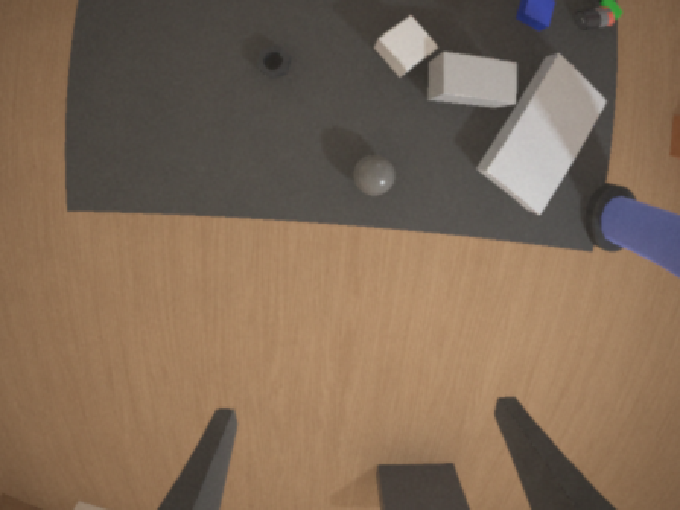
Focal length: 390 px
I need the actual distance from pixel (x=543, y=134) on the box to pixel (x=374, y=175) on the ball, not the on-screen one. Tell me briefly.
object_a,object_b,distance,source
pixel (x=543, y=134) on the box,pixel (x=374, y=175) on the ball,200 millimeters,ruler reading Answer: Using the given value, 200 millimeters.
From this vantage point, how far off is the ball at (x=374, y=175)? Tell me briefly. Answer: That's 380 millimeters.
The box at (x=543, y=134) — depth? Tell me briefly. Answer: Depth: 381 millimeters.
